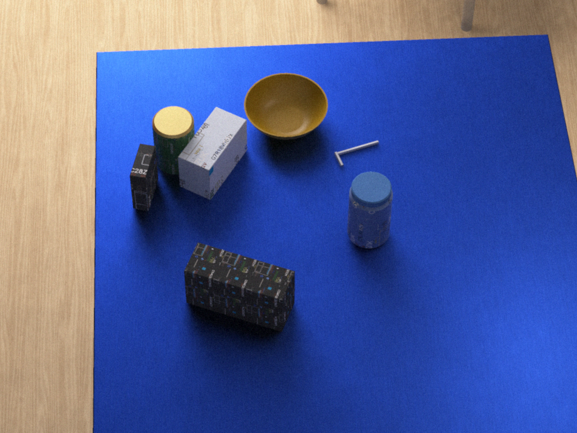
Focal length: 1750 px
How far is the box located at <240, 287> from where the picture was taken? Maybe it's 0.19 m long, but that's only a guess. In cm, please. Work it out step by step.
Actual span ≈ 19.1 cm
Edges: (185, 270), (294, 303)
Span in the image = √((294 - 185)² + (303 - 270)²) = 114 px
Distance from the camera = focal length × actual span / span in the image = 1750 × 19.1 / 114 = 293.2 cm
